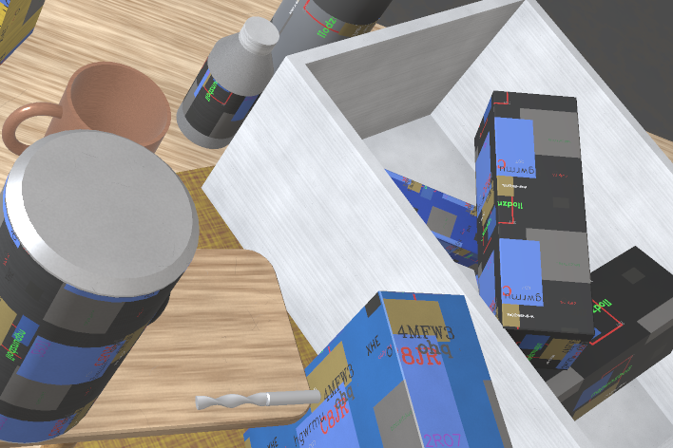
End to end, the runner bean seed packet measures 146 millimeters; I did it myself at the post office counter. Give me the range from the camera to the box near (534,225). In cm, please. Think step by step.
Actual size ≈ 20.7 cm
Edge pixels: (520, 93), (541, 367)
Size in pixels = √((541 - 520)² + (367 - 93)²) = 275 px
Focal length ≈ 1170 px
Depth = focal length × actual size / size in pixels = 1170 × 20.7 / 275 = 88.1 cm
